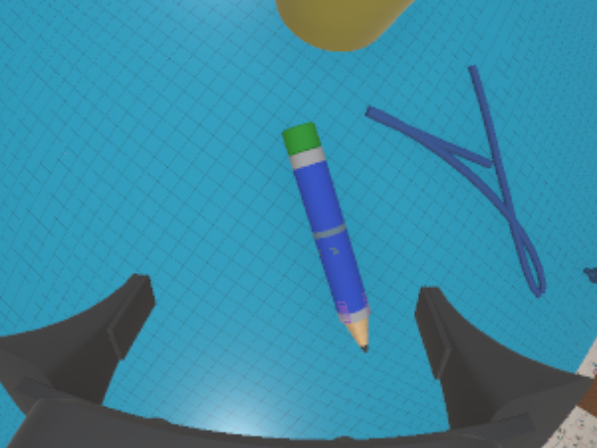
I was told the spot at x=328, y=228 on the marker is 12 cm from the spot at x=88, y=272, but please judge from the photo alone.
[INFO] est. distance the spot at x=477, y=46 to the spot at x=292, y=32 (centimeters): 13
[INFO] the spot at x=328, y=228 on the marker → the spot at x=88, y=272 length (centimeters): 15
